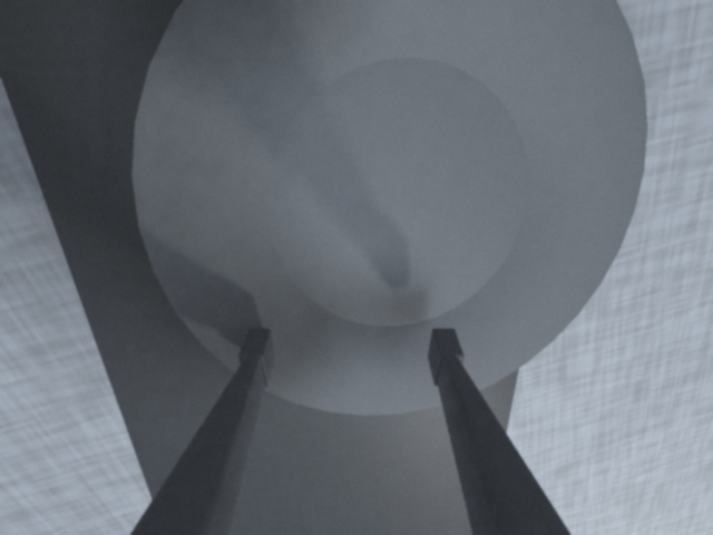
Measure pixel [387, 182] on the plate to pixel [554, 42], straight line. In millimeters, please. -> Roughly 75 mm.
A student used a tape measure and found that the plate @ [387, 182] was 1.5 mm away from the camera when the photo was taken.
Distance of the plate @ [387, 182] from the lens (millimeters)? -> 1.5 mm can't be right. It looks like about 141 mm.
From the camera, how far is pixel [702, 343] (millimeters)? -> Roughly 213 mm.
